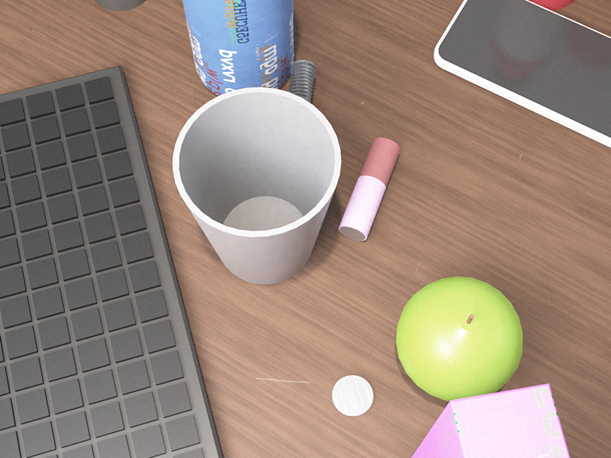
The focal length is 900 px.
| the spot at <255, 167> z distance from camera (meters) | 0.536 |
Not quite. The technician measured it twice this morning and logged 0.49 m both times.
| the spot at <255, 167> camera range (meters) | 0.49 |
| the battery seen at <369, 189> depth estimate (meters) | 0.503 |
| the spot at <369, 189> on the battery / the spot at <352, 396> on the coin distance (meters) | 0.114 |
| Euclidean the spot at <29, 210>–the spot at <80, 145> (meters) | 0.047 |
